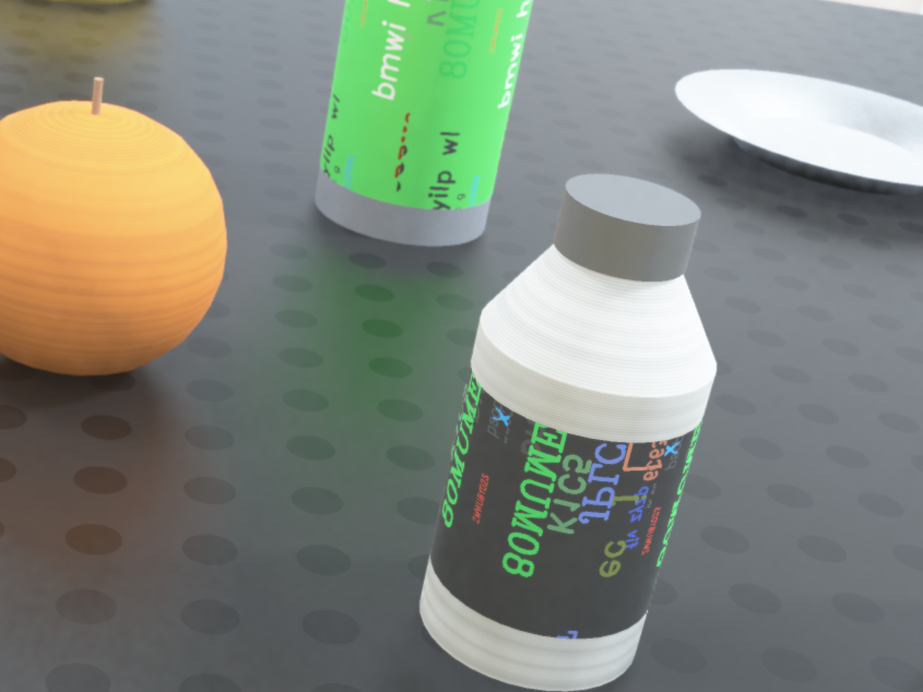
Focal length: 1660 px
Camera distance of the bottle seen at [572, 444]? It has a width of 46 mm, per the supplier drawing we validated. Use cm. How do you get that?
Physical span = 4.6 cm (your figure)
Opposite edges: (462, 403), (691, 460)
Apparent span = √((691 - 462)² + (460 - 403)²) = 236 px
Distance from the camera = focal length · physical span / apparent span = 1660 · 4.6 / 236 = 32.4 cm
